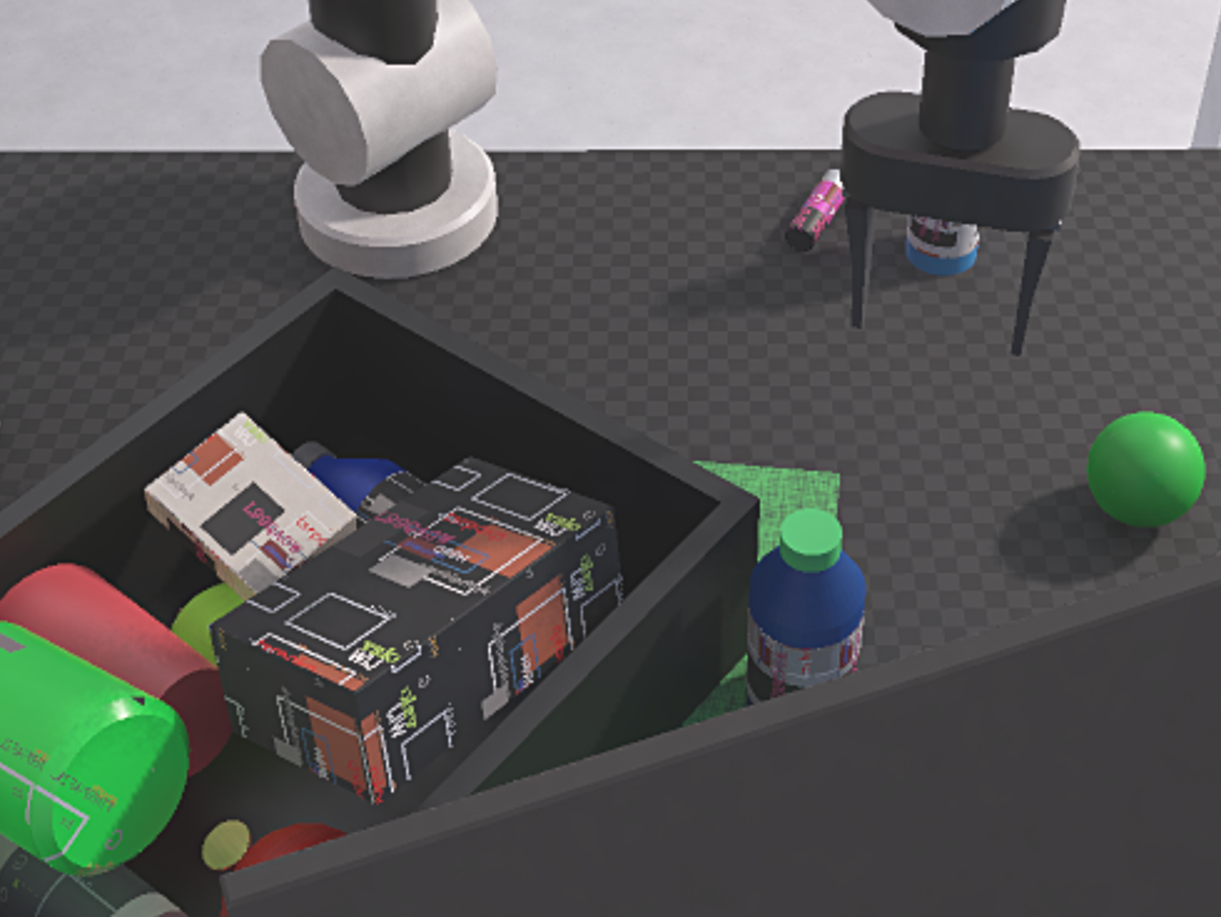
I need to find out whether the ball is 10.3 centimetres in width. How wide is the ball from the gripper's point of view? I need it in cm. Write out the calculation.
Distance ≈ 108.3 cm
Endpoints: (1087, 470), (1202, 470)
Span in the image = 1202 − 1087 = 115 px
Focal length ≈ 1900 px
Real span = distance × span in the image ÷ focal length = 108.3 × 115 ÷ 1900 = 6.6 cm
